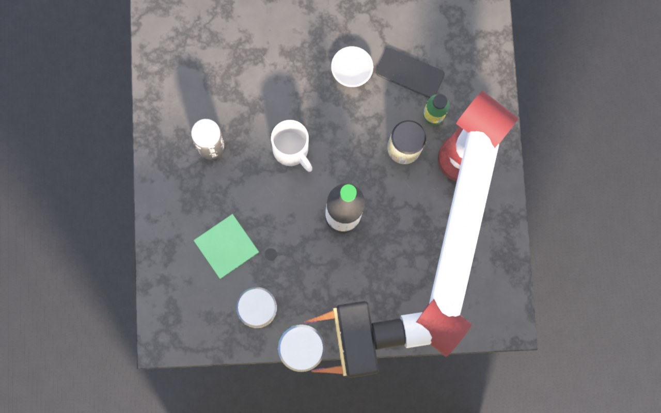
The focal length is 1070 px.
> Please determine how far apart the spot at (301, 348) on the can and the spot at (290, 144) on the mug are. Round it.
Roughly 57 centimetres
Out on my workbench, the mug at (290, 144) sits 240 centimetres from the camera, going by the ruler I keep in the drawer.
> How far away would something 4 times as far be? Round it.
960 centimetres
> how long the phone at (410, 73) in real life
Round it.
Roughly 15 centimetres
